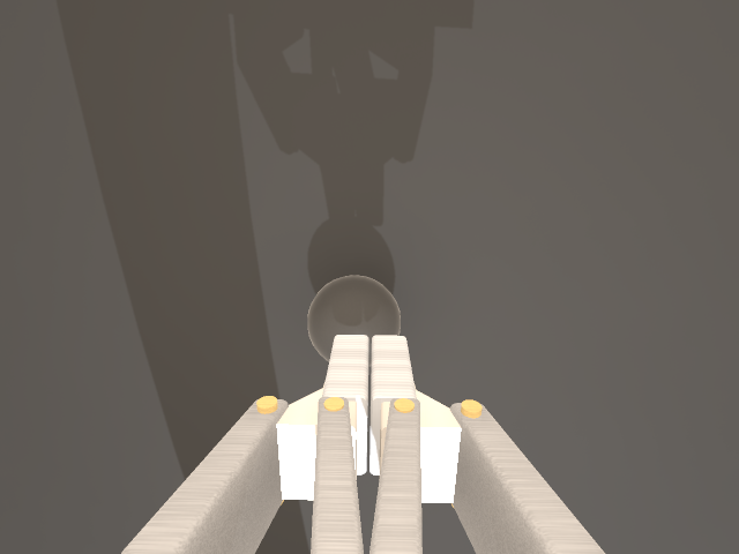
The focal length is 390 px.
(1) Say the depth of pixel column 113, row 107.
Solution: 6.6 inches
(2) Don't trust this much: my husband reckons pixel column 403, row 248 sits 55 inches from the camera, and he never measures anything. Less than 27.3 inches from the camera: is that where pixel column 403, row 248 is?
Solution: yes
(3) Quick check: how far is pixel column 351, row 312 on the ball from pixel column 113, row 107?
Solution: 5.4 inches
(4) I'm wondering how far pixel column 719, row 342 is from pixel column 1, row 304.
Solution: 13.8 inches
